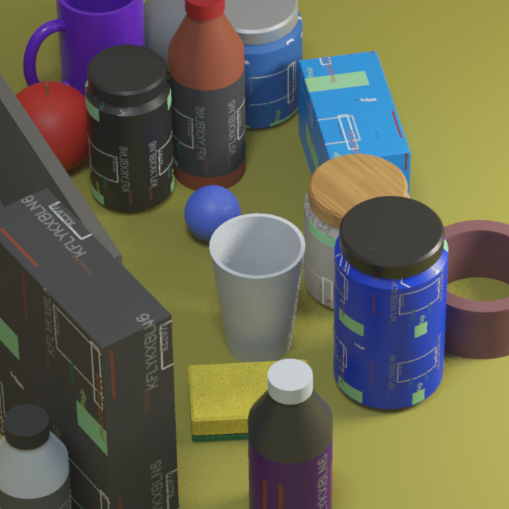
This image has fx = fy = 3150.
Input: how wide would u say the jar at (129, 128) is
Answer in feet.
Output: The true width of the jar at (129, 128) is 0.2 feet.
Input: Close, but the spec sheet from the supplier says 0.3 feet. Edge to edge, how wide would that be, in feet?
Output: The jar at (129, 128) measures 0.3 feet across.
